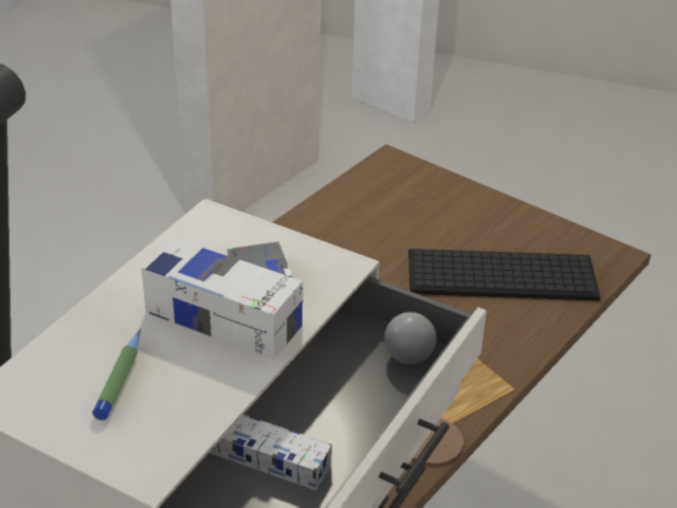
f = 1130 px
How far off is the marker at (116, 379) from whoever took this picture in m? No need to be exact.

The depth is 1.3 meters.

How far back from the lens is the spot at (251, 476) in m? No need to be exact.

1.3 meters, roughly.

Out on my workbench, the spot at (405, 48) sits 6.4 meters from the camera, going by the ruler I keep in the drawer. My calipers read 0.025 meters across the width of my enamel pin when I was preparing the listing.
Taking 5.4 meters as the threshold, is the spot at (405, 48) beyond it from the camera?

yes

